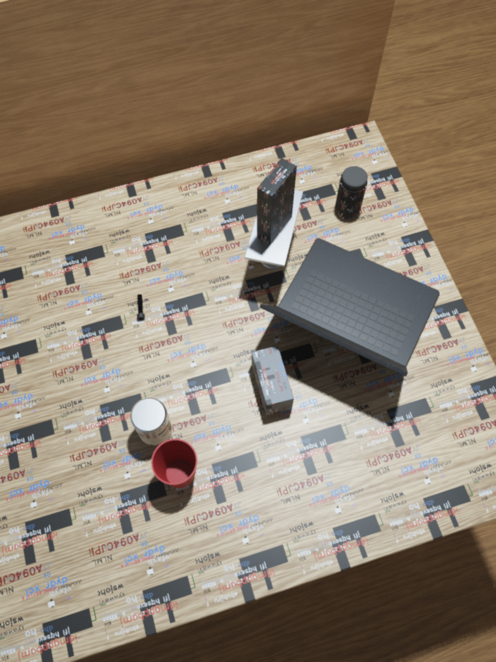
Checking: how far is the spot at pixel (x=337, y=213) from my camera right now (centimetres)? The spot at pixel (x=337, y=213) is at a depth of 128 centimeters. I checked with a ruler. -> 128
